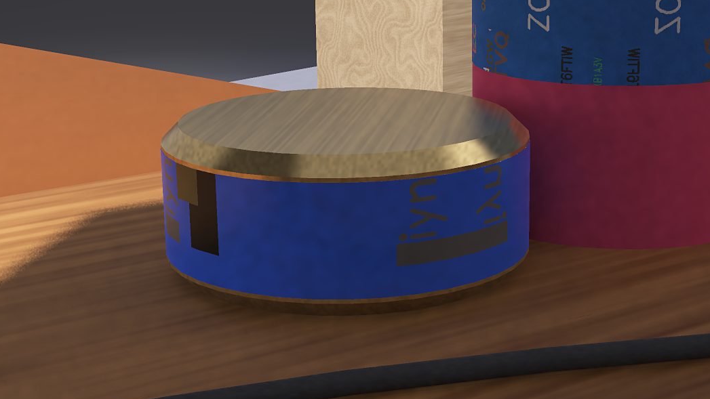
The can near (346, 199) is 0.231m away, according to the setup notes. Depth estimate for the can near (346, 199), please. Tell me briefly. 0.231m, as you mentioned.
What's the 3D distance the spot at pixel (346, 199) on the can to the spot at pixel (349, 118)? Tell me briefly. Straight line: 0.033m.
